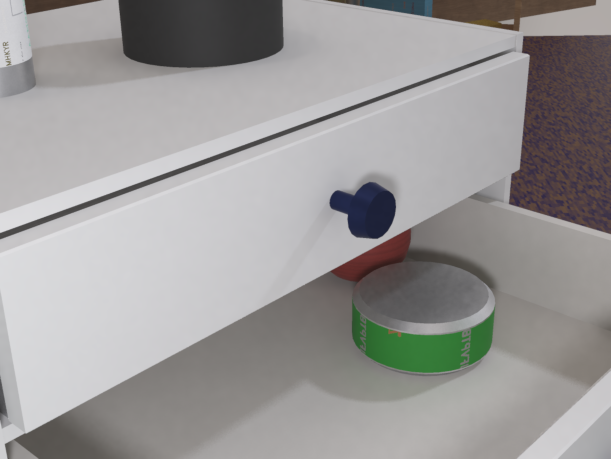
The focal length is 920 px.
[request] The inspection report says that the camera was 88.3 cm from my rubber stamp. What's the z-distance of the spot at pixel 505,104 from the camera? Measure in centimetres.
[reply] Around 55.2 cm
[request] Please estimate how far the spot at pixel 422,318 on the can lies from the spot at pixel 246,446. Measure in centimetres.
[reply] Around 12.4 cm
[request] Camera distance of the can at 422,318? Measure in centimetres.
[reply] Around 51.9 cm
